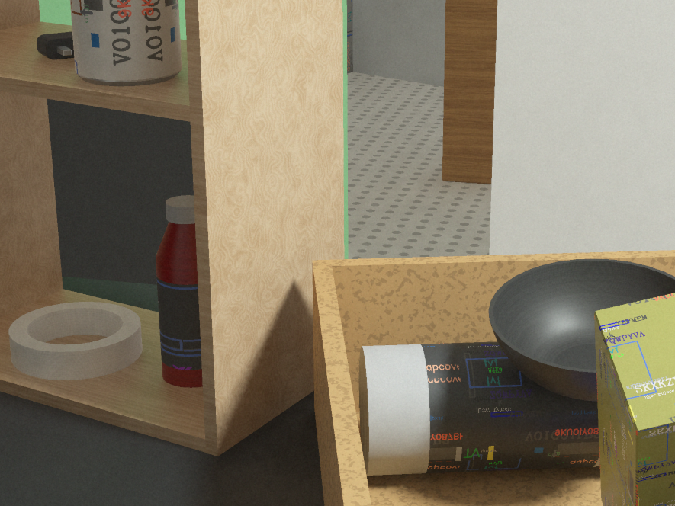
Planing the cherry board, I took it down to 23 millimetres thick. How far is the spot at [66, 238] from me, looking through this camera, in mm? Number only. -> 2328
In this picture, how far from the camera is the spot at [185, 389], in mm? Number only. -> 1078
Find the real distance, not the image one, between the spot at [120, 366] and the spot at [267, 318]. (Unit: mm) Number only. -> 156
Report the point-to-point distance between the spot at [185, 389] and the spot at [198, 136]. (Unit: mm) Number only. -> 241
